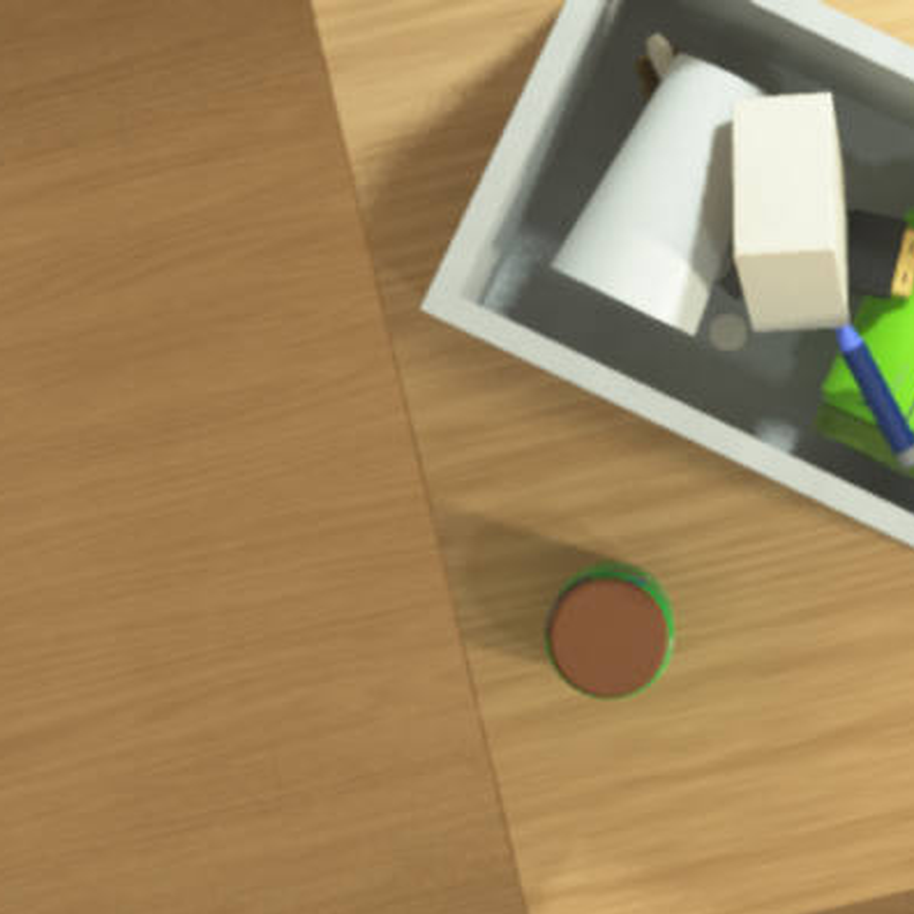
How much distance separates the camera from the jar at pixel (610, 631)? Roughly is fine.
138 centimeters

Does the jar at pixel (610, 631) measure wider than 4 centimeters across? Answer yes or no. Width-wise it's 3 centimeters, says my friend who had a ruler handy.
no

